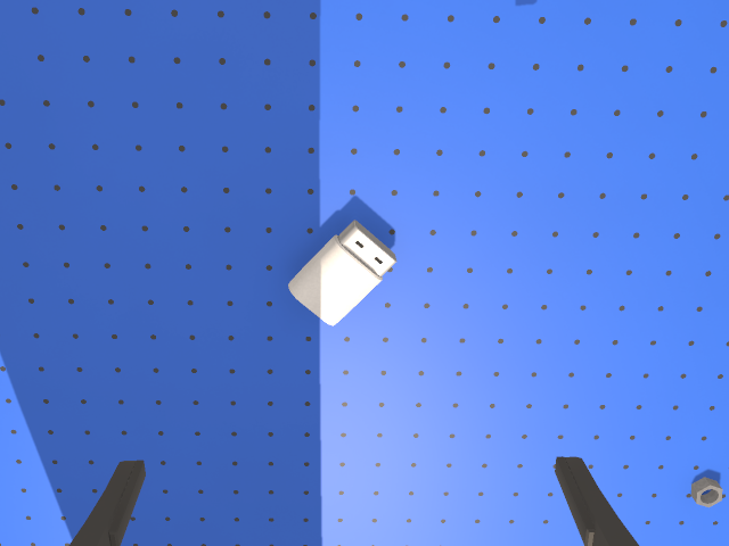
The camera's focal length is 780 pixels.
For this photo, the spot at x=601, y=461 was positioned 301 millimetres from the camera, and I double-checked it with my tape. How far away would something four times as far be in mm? 1204
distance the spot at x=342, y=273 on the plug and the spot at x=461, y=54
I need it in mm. 76
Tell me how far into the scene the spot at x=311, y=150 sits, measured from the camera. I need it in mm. 245
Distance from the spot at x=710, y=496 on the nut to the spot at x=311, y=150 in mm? 204
